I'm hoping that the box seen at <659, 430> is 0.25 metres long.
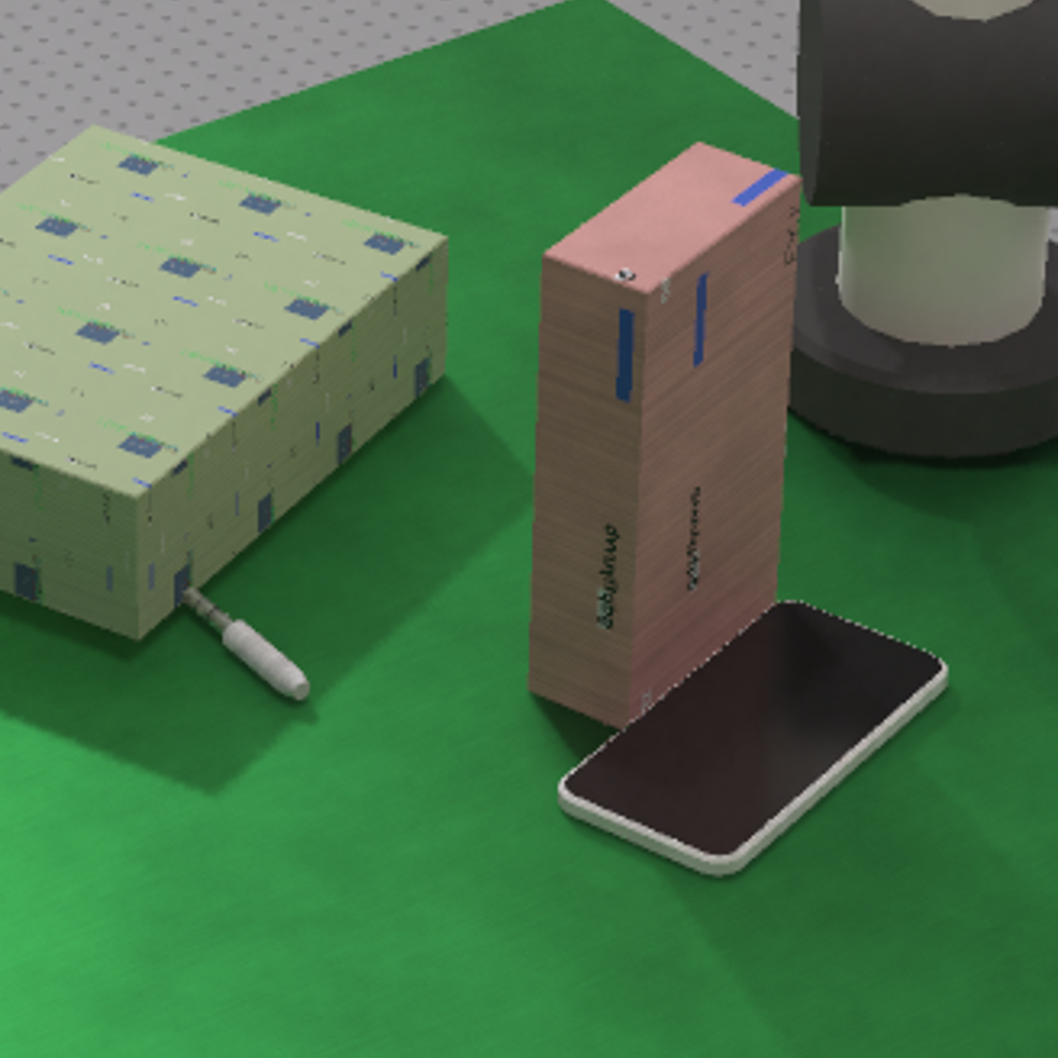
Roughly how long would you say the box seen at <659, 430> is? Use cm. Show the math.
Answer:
Distance from the camera ≈ 184.8 cm
Opposite edges: (642, 712), (675, 158)
Size in the image = sqrt((675 - 642)^2 + (712 - 158)^2) = 555 px
Focal length ≈ 5420 px
Physical size = distance from the camera * size in the image / focal length = 184.8 * 555 / 5420 = 18.9 cm
